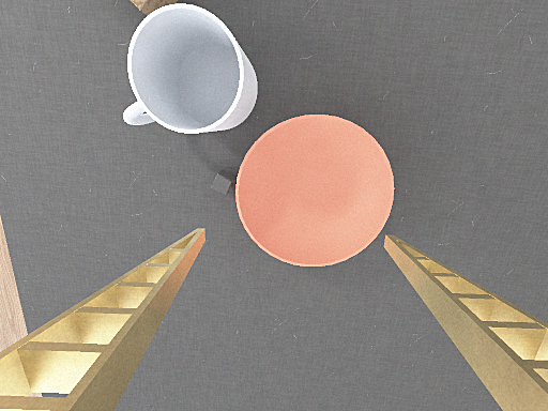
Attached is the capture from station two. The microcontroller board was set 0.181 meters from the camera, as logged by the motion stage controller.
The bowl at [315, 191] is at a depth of 0.327 meters.
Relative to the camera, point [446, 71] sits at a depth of 0.286 meters.
